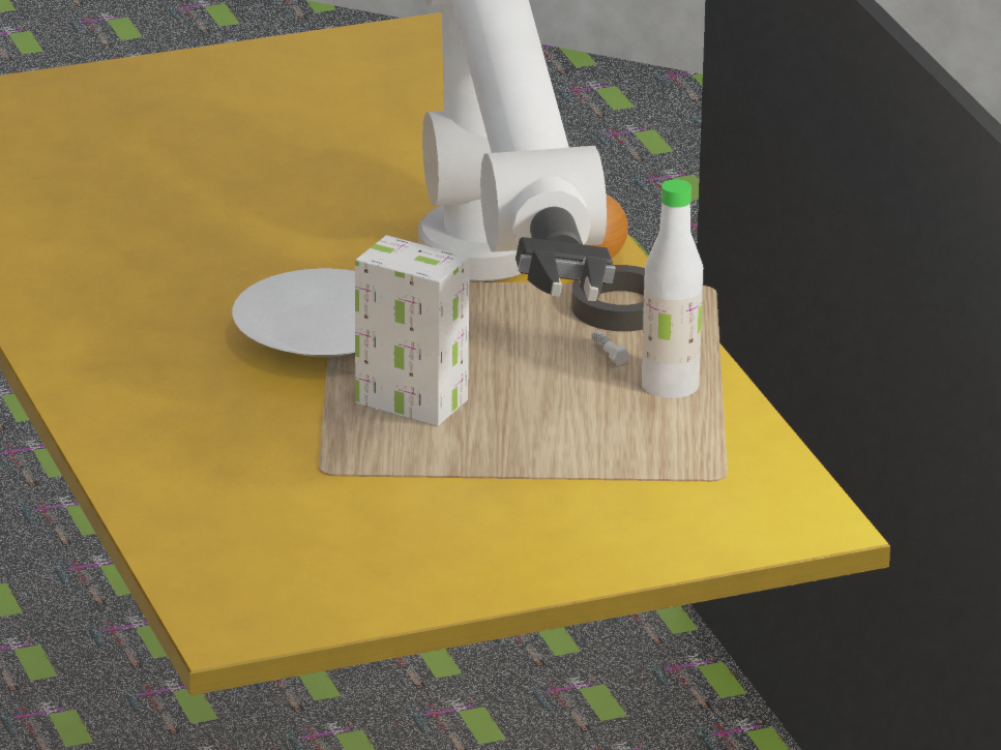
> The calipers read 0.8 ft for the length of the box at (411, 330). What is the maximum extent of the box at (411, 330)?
0.8 ft end to end.
